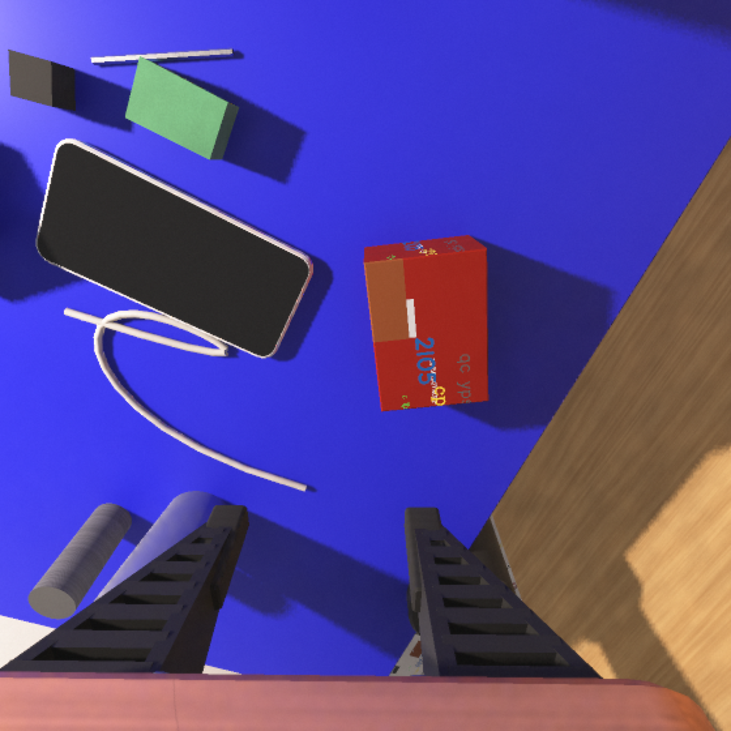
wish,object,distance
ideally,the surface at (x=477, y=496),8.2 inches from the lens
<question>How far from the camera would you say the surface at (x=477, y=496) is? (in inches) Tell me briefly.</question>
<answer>13.7 inches from the camera.</answer>
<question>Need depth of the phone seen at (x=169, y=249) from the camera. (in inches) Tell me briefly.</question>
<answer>Roughly 10.5 inches.</answer>
